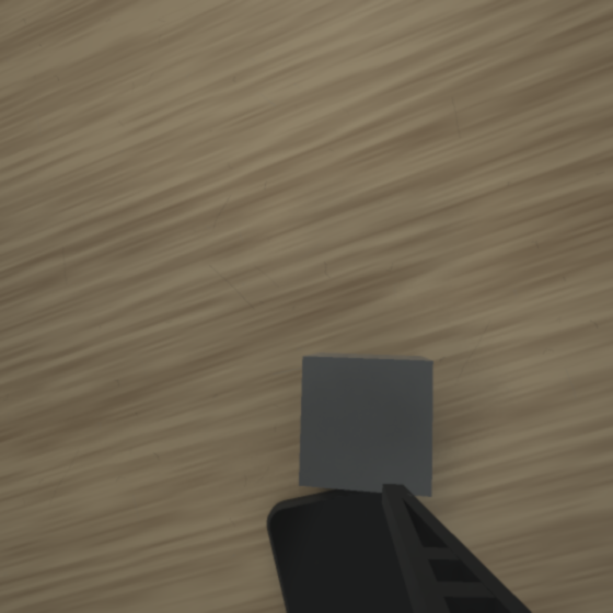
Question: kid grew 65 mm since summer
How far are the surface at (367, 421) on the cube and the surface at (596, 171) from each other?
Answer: About 156 mm

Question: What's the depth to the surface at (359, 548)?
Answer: About 204 mm

